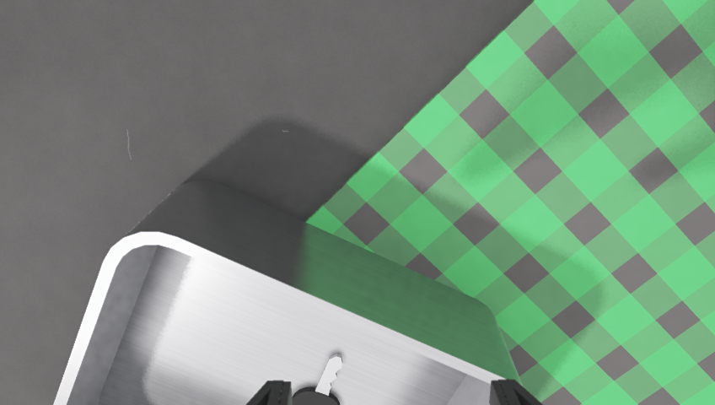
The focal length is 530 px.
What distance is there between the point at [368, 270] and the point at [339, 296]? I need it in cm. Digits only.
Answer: 3.1
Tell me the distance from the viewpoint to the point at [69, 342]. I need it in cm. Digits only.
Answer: 25.7
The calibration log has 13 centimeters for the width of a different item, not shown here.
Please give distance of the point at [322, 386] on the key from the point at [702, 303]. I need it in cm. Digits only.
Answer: 17.7
